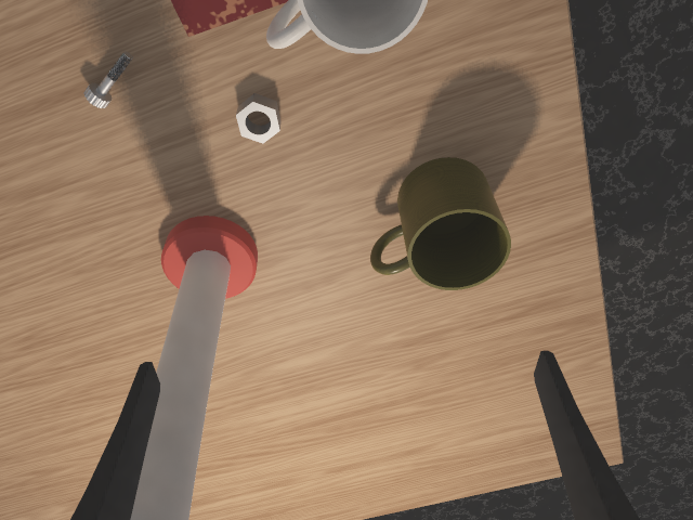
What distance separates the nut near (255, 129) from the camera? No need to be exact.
48 cm
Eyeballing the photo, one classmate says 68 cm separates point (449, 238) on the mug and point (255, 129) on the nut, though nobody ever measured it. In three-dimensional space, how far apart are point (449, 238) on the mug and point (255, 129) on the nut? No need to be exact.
21 cm
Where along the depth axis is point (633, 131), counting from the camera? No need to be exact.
118 cm
